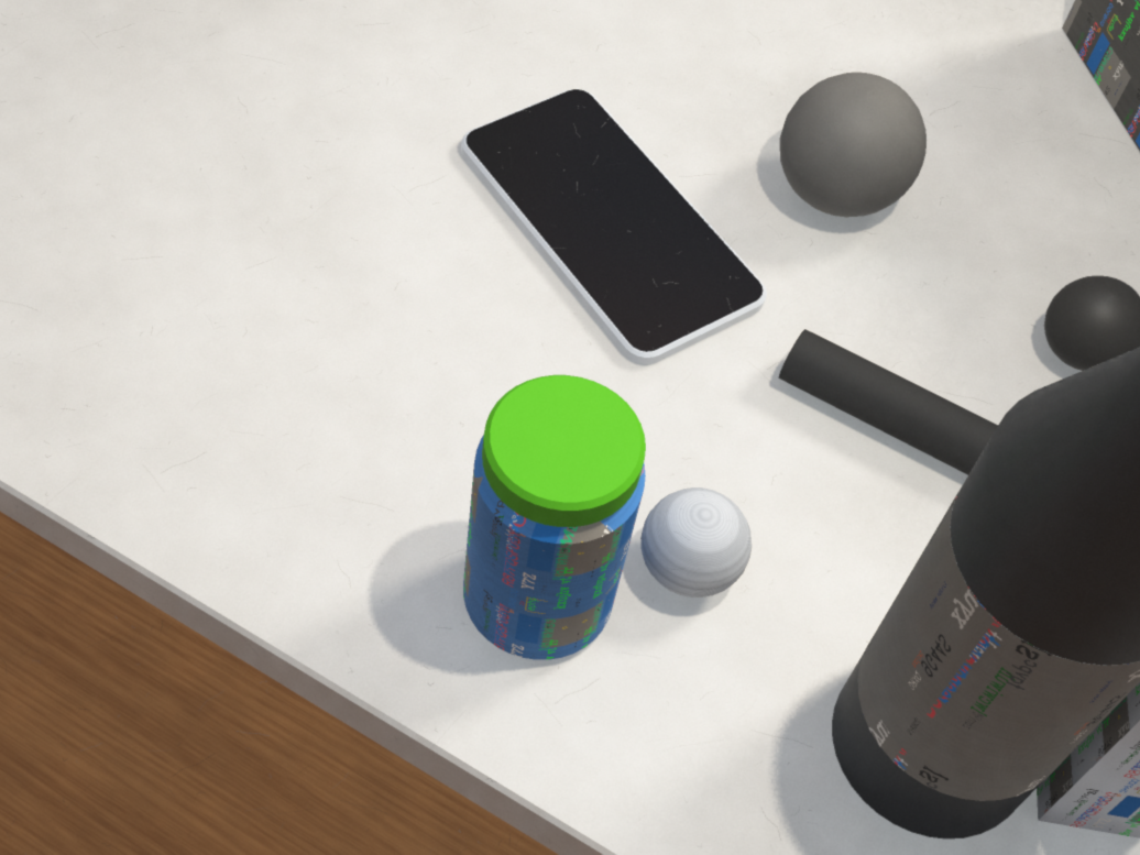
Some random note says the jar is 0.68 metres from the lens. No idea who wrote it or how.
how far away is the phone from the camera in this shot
0.72 metres

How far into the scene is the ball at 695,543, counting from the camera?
0.589 metres

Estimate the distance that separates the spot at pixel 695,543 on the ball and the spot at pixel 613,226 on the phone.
0.191 metres

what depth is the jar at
0.511 metres

